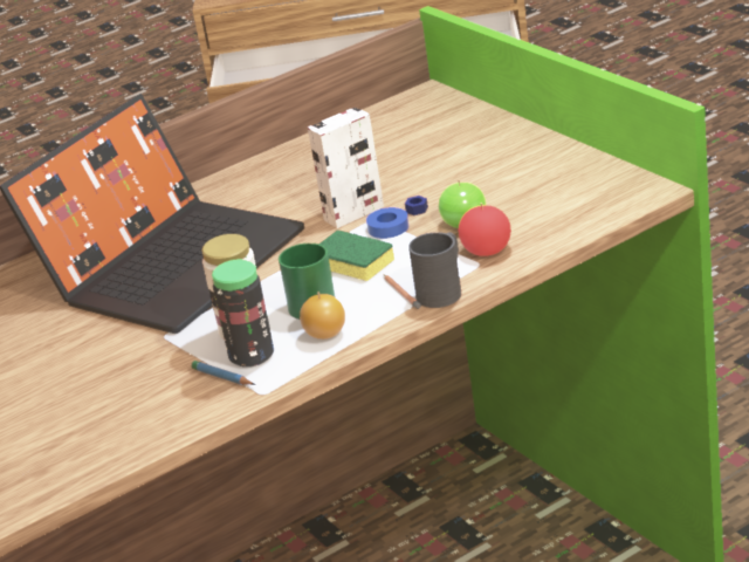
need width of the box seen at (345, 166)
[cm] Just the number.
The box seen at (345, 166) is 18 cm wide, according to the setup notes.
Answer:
18
